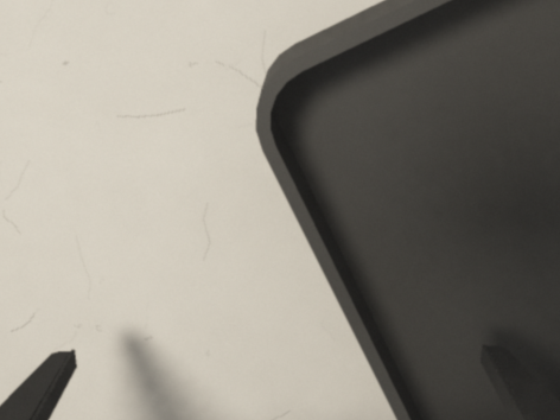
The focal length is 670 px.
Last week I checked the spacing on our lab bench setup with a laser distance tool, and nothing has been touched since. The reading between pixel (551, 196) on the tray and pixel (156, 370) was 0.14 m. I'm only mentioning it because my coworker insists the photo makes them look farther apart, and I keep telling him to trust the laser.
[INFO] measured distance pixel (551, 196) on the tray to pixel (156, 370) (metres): 0.14
